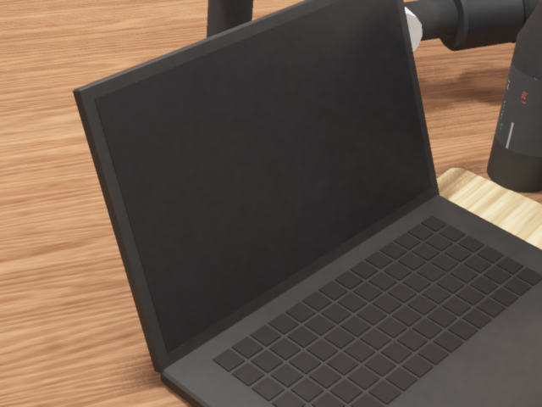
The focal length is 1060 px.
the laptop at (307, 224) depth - 0.819 metres
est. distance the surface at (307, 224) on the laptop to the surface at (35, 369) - 0.232 metres
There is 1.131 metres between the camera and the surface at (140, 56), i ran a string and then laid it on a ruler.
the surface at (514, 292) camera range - 0.828 metres
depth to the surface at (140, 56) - 1.131 metres
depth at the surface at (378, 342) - 0.767 metres
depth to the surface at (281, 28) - 0.783 metres
